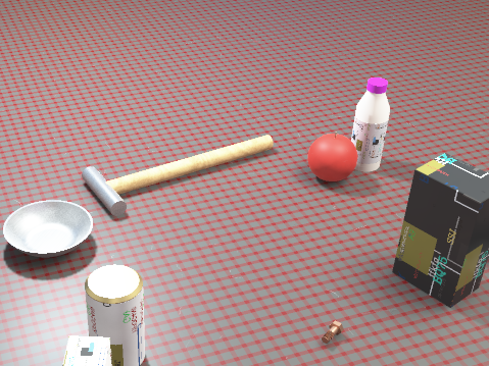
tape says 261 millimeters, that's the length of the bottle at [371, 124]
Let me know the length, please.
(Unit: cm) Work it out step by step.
Real size = 26.1 cm (from the question)
Answer: 26.1 cm
